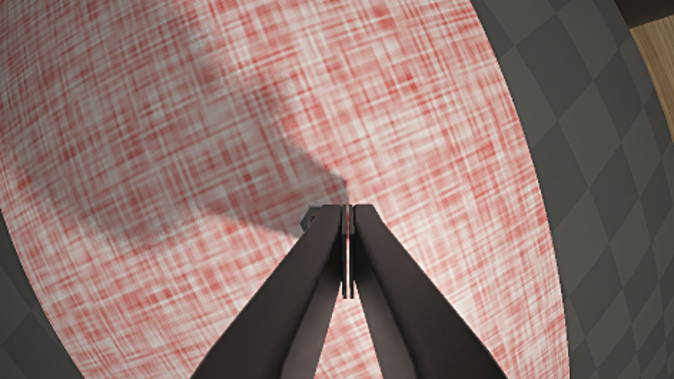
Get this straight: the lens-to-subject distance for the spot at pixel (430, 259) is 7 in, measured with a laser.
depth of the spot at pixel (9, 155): 5 in
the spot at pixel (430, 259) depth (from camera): 7 in
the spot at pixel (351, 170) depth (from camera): 7 in
